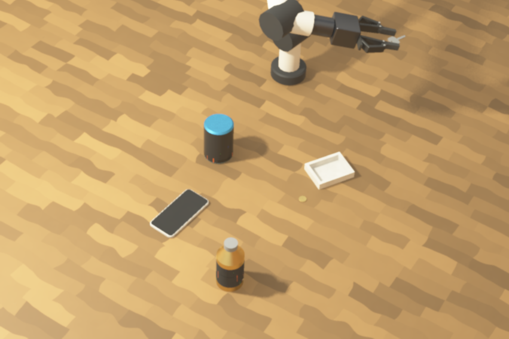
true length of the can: 0.12 m
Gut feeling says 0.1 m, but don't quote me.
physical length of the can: 0.12 m
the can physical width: 0.07 m
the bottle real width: 0.06 m
